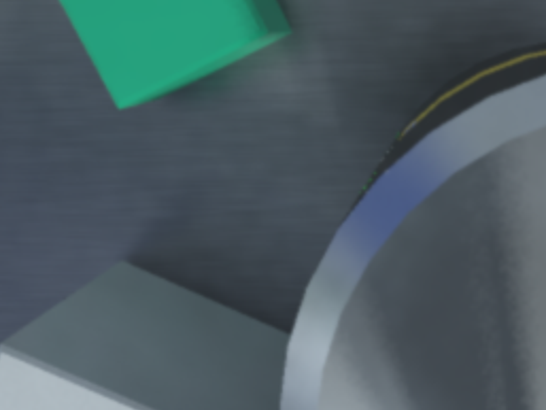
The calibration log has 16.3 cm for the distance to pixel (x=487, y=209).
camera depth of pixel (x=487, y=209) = 16.3 cm.
